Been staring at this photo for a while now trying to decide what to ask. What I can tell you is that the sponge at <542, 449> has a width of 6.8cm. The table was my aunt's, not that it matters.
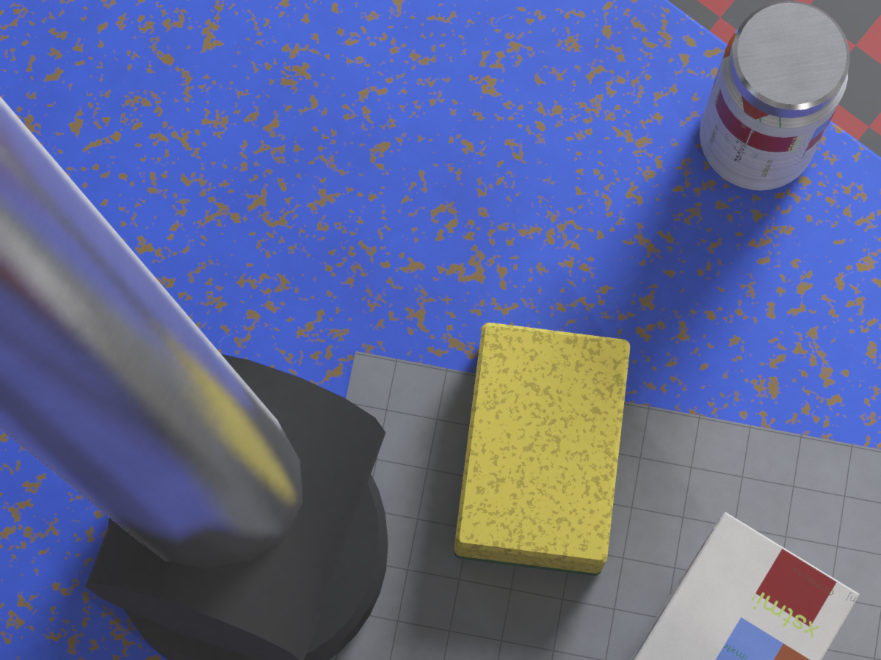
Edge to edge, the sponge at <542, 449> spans 6.8cm.
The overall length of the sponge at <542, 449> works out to 10.8cm.
